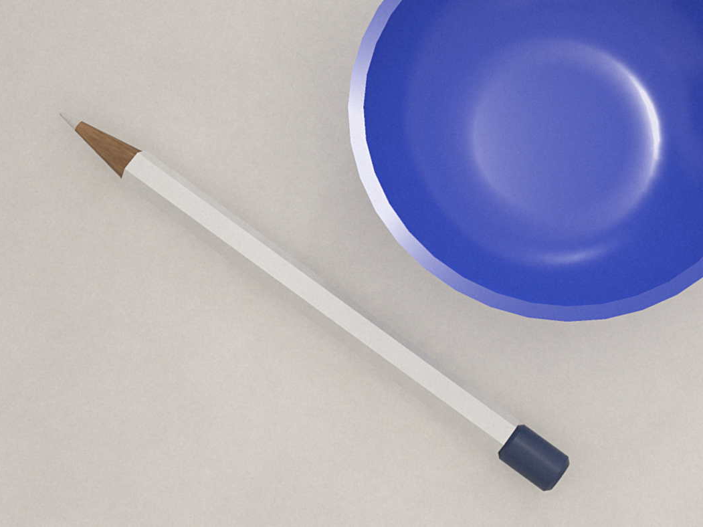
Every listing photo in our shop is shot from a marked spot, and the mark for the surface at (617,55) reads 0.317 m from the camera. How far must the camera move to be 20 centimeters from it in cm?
11.7 centimeters.

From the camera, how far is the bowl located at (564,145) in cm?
31.3 centimeters.

